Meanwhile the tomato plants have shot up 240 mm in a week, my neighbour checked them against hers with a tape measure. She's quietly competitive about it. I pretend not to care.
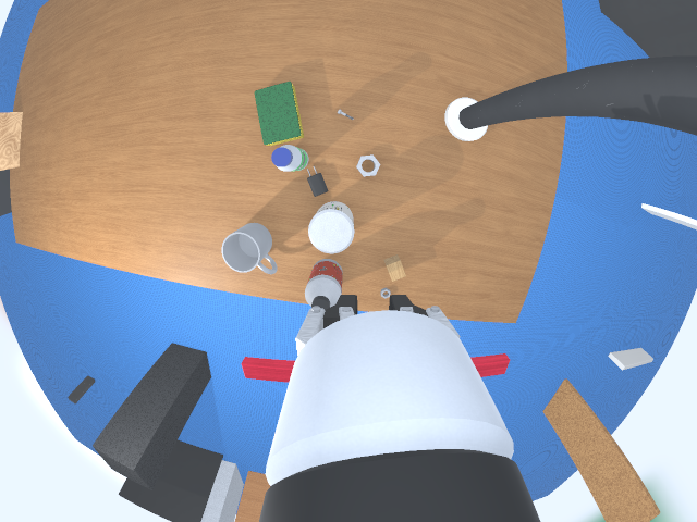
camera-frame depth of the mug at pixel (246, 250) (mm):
552
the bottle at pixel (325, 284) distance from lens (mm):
458
